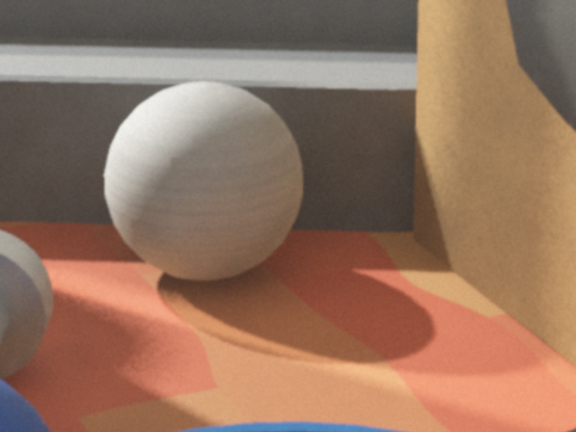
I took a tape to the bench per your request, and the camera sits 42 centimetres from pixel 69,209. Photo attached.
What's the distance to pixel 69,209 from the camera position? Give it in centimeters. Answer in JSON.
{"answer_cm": 42}

